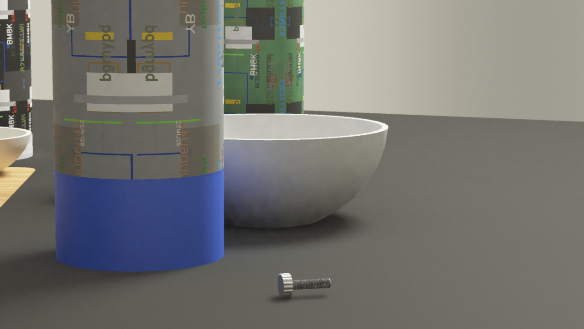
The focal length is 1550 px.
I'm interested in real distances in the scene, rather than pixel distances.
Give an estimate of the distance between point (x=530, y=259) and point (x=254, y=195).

About 13.8 cm apart.

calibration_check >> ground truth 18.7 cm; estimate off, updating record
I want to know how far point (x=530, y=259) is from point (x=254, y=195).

Based on your figure, 18.7 cm.

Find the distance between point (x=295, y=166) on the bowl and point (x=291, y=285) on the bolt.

It comes to 18.5 cm.

